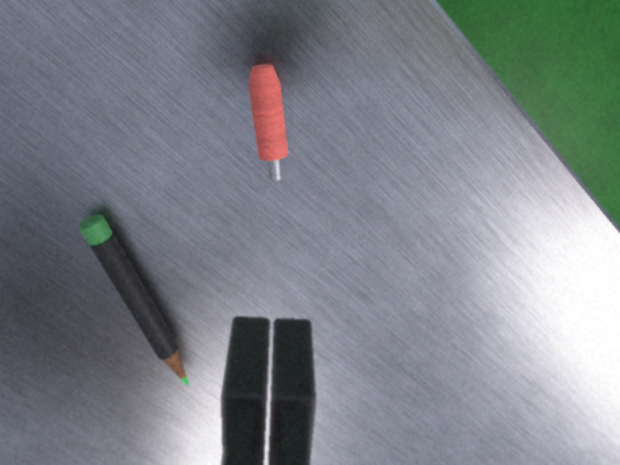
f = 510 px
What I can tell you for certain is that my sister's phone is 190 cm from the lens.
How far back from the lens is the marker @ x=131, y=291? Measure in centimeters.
23.2
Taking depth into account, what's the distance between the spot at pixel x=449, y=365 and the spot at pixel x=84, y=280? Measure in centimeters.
19.4
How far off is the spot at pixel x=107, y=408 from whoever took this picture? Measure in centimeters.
28.1
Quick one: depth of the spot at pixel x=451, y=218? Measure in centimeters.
23.7
